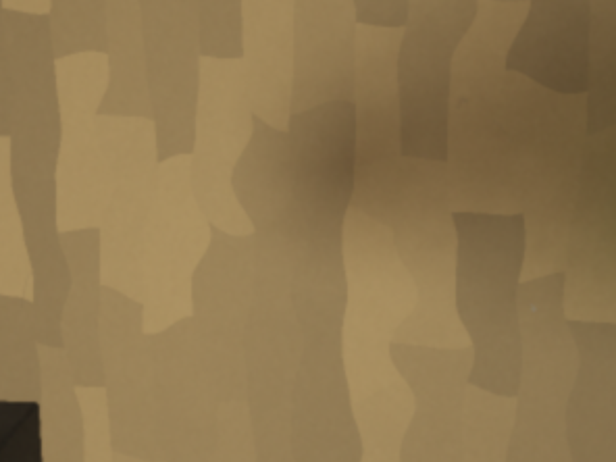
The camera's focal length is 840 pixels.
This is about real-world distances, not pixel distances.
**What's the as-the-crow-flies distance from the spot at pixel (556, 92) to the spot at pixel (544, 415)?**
Somewhere around 7.9cm.

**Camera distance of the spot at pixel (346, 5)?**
20.9cm from the camera.

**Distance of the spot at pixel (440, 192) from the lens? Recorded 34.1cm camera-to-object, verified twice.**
That's 34.1cm.

